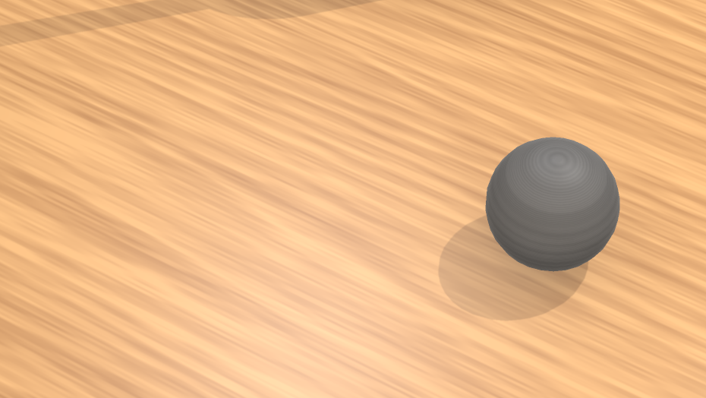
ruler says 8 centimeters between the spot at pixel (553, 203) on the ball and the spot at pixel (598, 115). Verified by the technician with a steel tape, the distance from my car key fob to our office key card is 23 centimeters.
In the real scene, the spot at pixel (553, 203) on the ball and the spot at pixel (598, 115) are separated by 8 centimeters, point to point.
